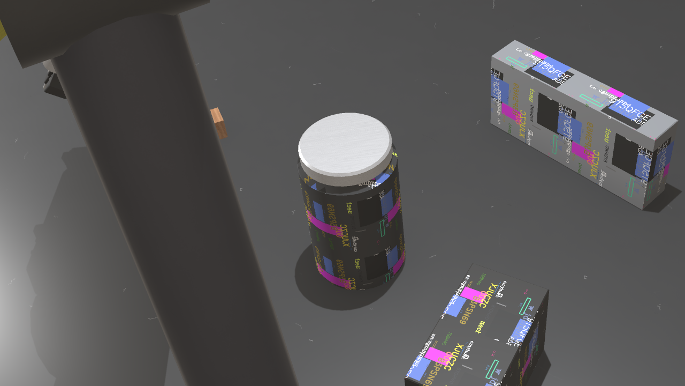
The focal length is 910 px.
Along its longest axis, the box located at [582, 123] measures 19.5cm.
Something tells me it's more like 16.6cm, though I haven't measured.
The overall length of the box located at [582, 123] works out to 19.5cm.
